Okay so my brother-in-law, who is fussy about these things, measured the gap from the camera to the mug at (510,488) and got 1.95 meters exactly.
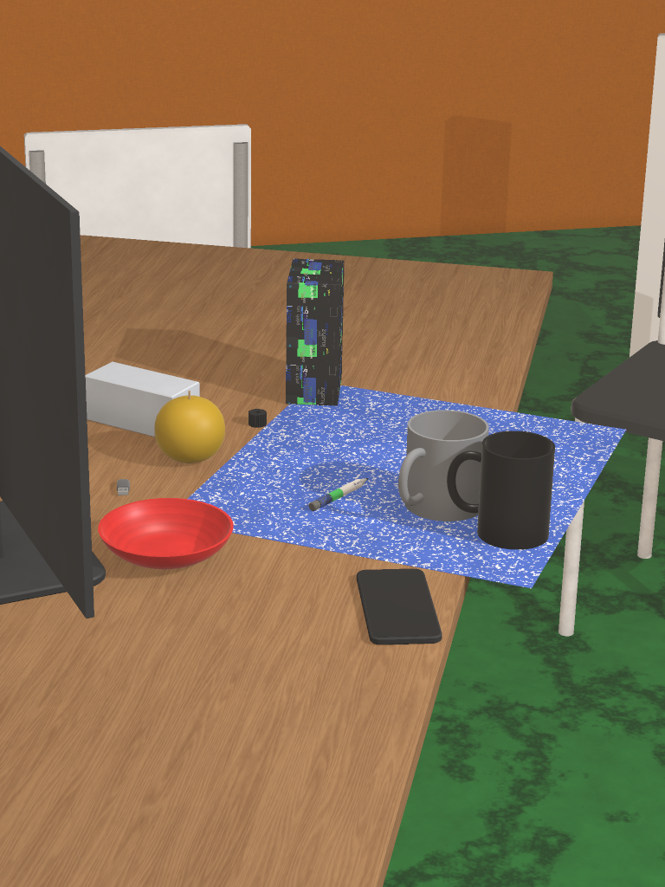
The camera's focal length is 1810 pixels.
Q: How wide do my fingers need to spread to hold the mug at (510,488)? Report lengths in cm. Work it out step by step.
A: Distance from the camera = 195.0 cm (from the question)
Edges: (447, 485), (550, 492)
Span in pixels = √((550 - 447)² + (492 - 485)²) = 103 px
Actual span = distance from the camera × span in pixels / focal length = 195.0 × 103 / 1810 = 11.1 cm
